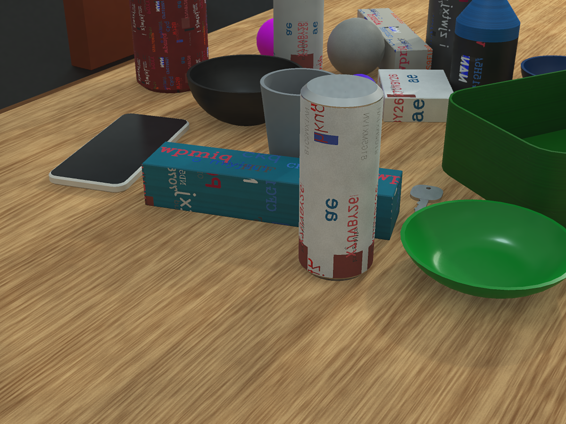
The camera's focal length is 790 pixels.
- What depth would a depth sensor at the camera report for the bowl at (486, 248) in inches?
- About 22.8 inches.
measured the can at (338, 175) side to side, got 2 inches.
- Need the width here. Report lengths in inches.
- 2 inches.
